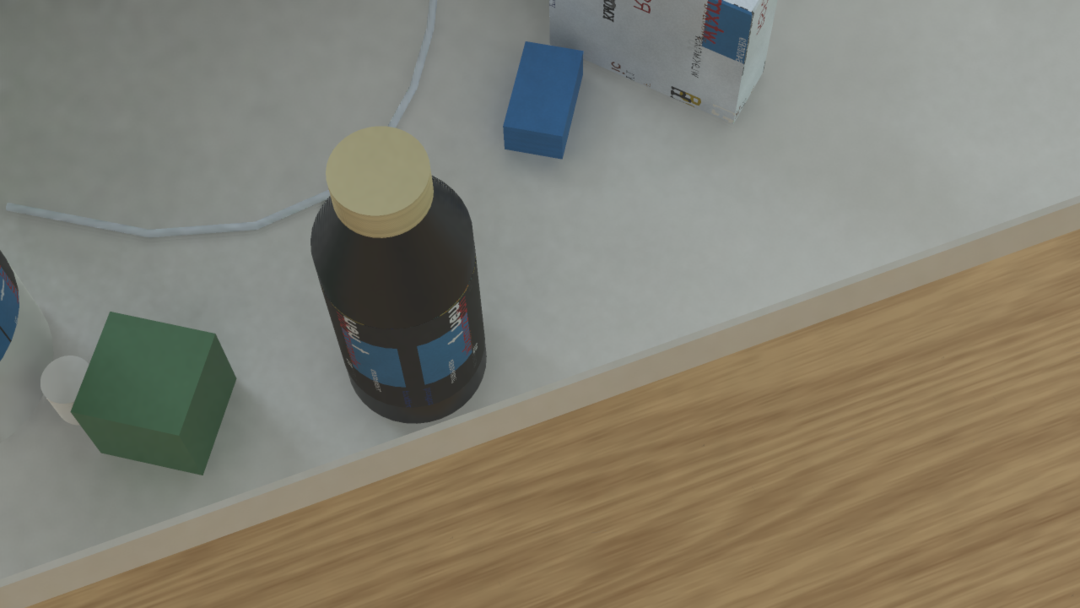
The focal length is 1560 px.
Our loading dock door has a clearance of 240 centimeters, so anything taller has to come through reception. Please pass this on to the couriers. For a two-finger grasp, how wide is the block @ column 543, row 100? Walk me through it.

Distance ≈ 59.5 cm
Opposite edges: (512, 92), (575, 107)
Size in the image = √((575 - 512)² + (107 - 92)²) = 65 px
True size = distance × size in the image / focal length = 59.5 × 65 / 1560 = 2.5 cm
